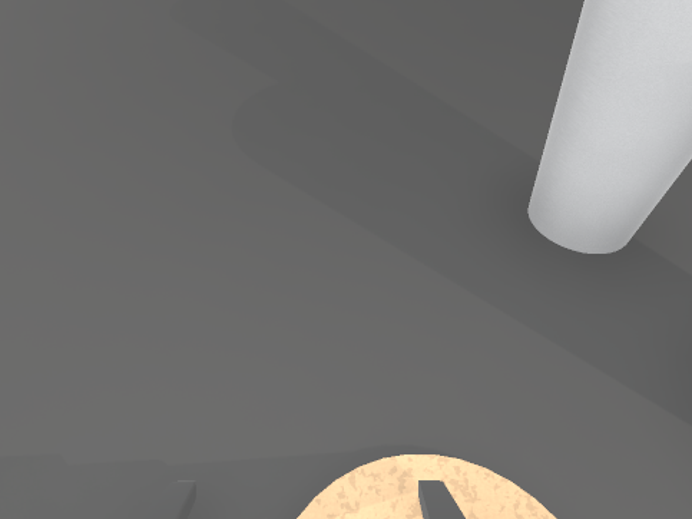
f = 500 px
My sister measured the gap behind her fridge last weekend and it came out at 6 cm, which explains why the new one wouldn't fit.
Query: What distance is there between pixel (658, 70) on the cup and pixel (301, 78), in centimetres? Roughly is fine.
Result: 22 cm.
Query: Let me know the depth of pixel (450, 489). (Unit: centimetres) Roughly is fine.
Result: 14 cm.
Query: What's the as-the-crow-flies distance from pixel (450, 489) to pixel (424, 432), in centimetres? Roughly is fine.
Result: 2 cm.
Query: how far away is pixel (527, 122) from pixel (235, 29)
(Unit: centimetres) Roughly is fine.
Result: 23 cm.
